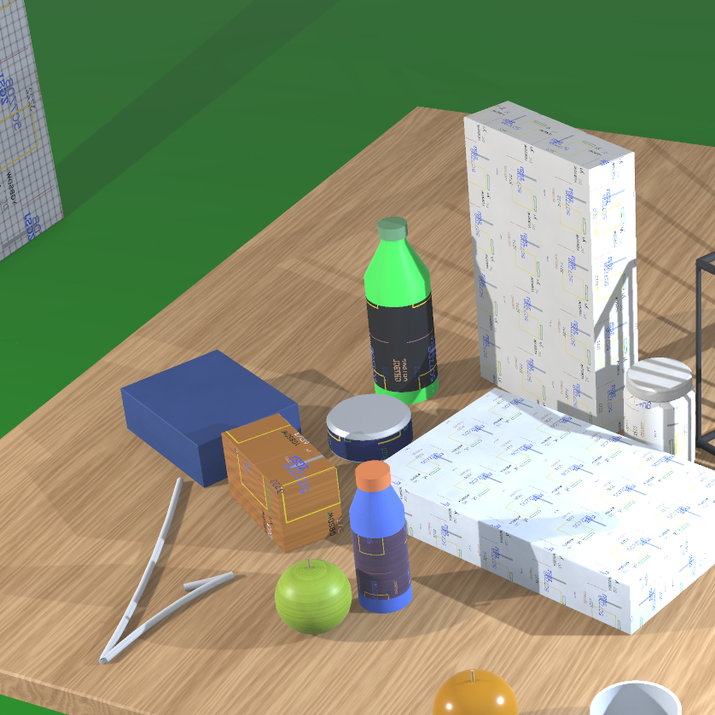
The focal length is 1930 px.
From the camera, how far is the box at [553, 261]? 1.87 m
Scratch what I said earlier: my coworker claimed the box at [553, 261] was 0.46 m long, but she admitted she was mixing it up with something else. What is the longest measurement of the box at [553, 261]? 0.3 m
